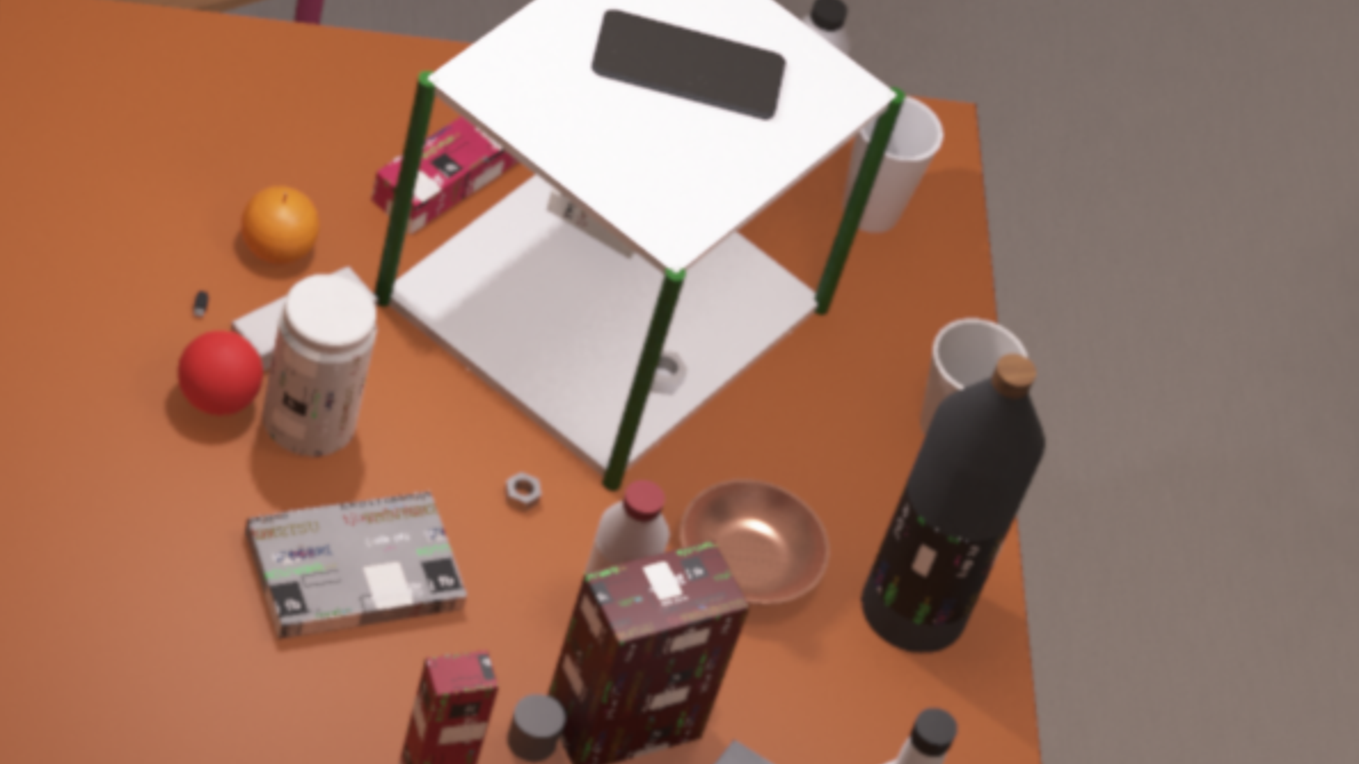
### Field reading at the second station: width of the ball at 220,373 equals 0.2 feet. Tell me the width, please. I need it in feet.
0.2 feet

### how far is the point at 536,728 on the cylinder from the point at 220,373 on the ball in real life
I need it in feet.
1.2 feet

